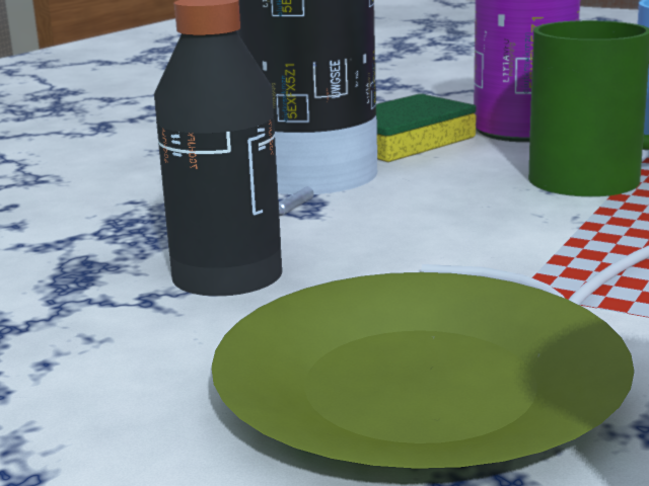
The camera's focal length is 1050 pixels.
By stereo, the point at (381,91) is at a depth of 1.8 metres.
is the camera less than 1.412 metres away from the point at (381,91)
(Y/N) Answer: N
